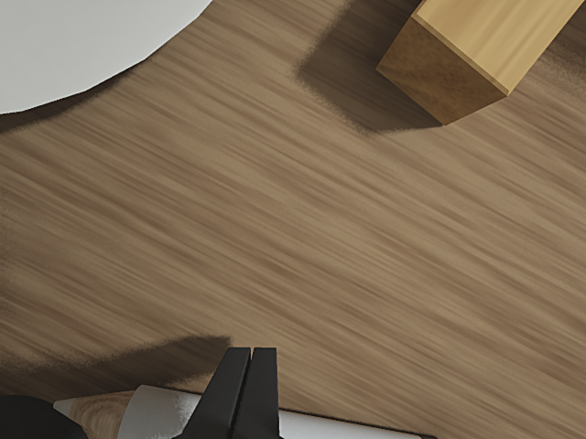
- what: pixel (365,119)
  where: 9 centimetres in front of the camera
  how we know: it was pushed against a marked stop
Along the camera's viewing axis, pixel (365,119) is 9 centimetres out.
